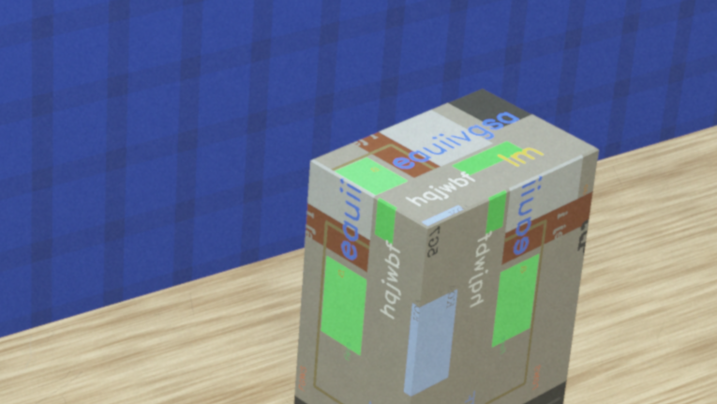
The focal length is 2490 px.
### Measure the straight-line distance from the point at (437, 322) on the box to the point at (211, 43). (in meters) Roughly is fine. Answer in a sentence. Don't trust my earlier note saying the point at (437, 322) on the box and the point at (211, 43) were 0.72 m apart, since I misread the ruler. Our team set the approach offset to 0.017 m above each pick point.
Between the point at (437, 322) on the box and the point at (211, 43), the distance is 0.54 m.

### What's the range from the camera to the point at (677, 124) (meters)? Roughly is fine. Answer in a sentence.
The camera depth at the point at (677, 124) is 1.73 m.

